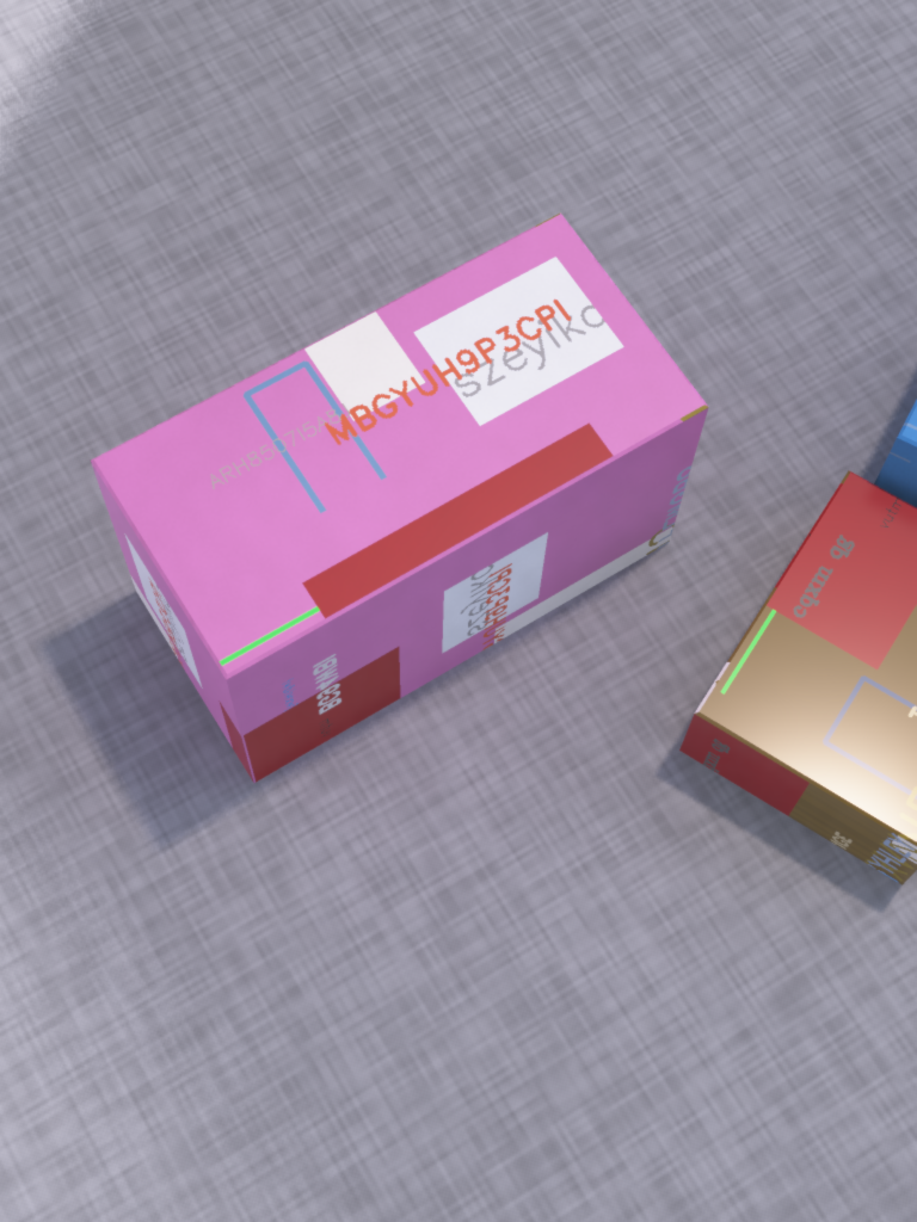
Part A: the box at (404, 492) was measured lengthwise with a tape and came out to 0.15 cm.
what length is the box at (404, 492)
That 0.15 cm doesn't fit this picture. I'd estimate 0.15 m.
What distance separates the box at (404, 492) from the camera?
About 0.448 m.
